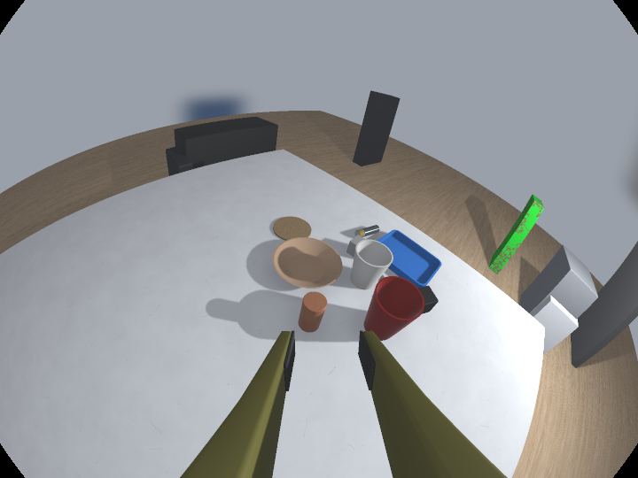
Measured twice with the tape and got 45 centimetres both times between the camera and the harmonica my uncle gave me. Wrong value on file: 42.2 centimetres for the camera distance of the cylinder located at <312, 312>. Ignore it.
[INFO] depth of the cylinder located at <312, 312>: 32.7 centimetres
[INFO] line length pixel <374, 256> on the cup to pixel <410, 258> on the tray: 14.2 centimetres
